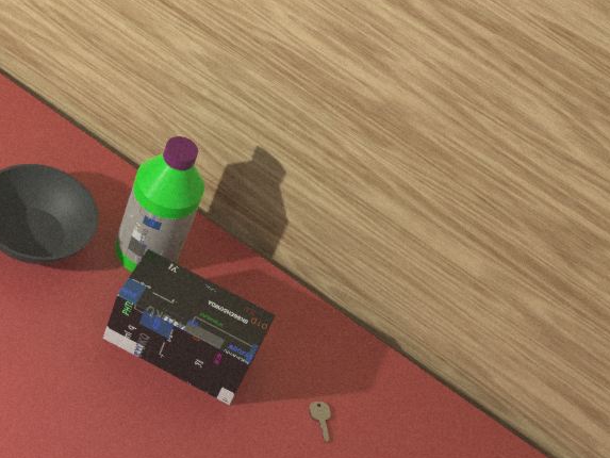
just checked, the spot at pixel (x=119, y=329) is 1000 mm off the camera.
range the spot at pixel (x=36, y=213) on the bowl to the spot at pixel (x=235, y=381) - 231 mm
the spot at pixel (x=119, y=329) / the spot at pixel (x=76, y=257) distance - 92 mm
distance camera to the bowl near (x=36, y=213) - 1070 mm
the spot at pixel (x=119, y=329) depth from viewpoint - 1000 mm
